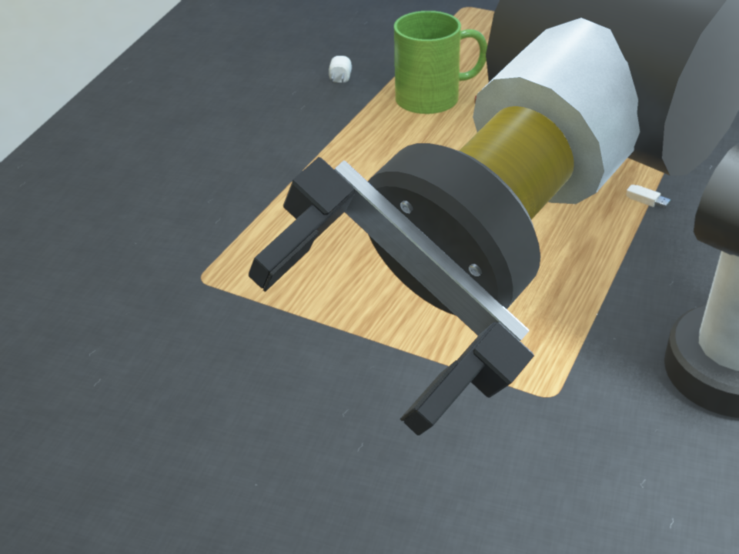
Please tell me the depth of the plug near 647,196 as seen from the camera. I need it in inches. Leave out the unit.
39
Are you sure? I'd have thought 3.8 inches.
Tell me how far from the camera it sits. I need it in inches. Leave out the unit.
39
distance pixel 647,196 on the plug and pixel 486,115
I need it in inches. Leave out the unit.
25.2
